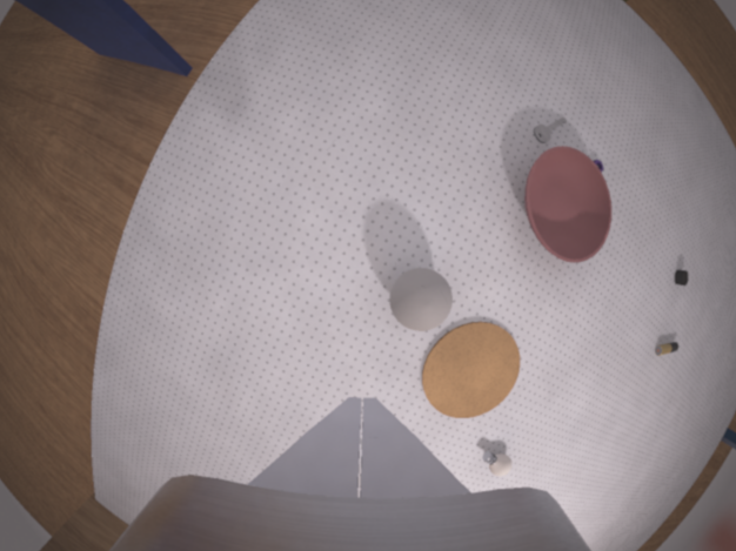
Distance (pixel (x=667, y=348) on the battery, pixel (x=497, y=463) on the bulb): 280 mm
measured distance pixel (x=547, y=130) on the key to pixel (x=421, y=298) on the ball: 210 mm
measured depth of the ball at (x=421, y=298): 206 mm
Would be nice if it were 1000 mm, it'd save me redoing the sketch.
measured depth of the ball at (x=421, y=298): 206 mm
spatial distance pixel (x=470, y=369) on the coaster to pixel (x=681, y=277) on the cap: 326 mm
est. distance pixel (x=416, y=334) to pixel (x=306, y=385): 110 mm
